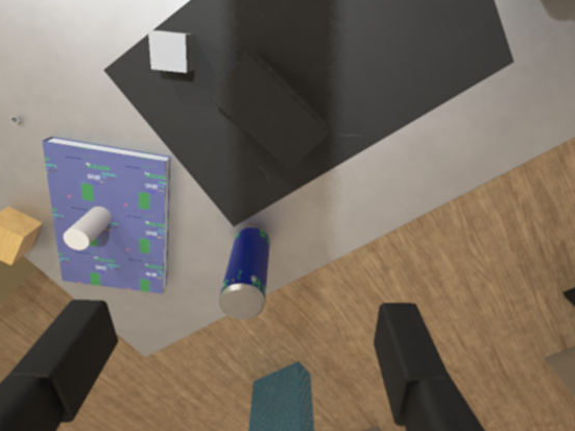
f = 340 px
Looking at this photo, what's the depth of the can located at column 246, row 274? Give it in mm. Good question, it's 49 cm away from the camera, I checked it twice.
490 millimetres
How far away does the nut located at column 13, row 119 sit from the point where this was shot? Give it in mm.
521 millimetres
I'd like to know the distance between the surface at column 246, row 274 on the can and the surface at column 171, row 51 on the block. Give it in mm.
318 millimetres
